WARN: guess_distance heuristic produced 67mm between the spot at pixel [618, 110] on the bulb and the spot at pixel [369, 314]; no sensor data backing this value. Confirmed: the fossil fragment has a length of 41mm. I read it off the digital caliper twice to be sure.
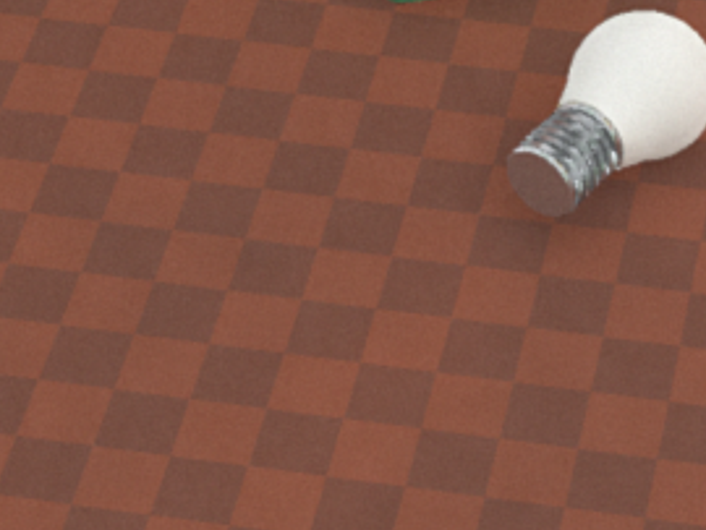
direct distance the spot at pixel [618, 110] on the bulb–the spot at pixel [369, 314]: 63mm.
